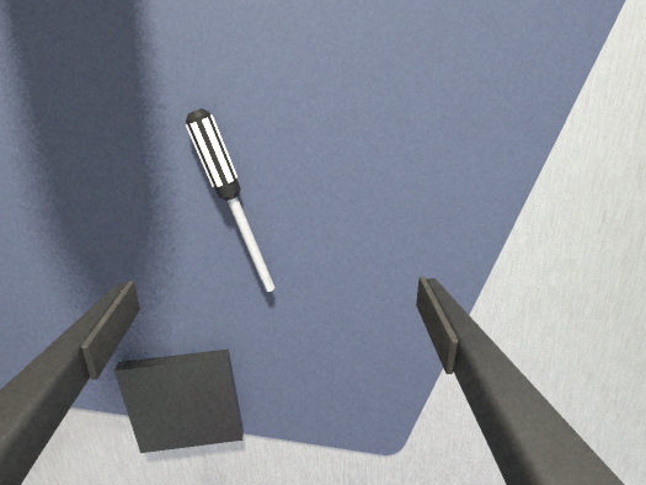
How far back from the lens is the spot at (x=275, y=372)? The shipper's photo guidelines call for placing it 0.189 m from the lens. 0.31 m
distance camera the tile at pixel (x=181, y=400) 0.298 m
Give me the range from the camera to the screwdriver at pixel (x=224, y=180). 0.24 m
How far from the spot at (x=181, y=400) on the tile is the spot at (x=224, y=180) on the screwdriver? 0.162 m
